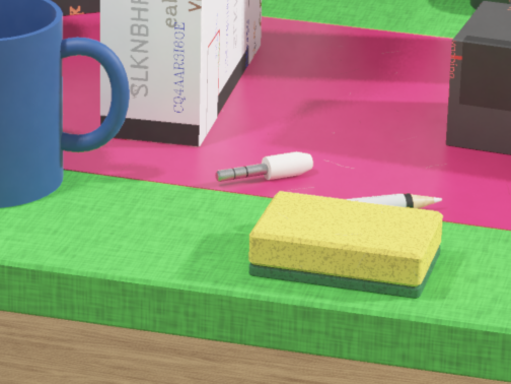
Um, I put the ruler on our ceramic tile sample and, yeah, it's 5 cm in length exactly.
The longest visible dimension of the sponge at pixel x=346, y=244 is 10 cm.
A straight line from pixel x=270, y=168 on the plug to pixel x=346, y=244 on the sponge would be 14 cm long.
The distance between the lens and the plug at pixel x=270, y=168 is 132 cm.
